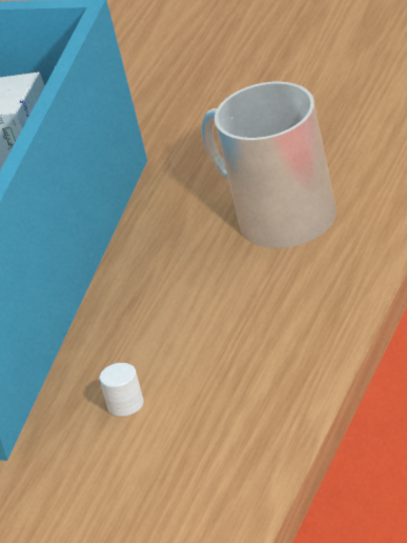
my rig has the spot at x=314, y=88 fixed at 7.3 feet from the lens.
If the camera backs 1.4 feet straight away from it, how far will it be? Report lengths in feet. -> It works out to 8.7 feet.
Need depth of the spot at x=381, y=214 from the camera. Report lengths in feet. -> Depth: 6.8 feet.
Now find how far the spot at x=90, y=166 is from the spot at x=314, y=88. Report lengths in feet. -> 0.8 feet
